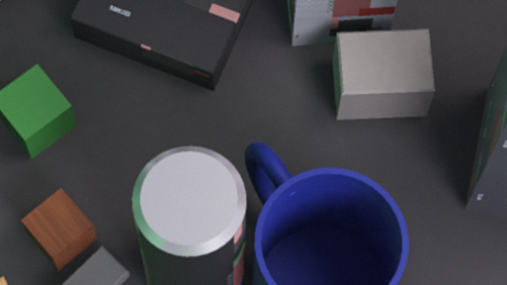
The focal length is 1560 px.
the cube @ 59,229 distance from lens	822 millimetres
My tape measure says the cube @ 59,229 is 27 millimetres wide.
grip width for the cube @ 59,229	27 millimetres
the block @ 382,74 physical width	49 millimetres
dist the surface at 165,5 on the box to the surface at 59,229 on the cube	130 millimetres
